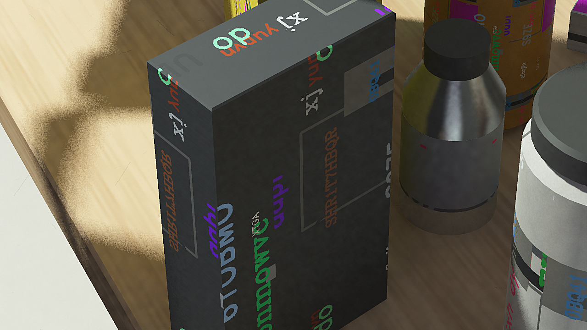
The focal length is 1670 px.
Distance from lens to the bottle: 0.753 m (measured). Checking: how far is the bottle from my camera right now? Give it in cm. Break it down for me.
Depth = 75.3 cm (your figure)
No estimate is needed, so the answer is 75.3 cm.
